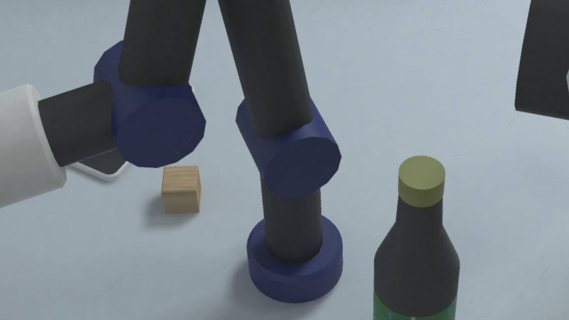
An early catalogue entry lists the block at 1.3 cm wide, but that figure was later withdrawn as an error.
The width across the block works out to 3.5 cm.
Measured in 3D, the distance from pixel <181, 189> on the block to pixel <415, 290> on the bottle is 29.7 cm.
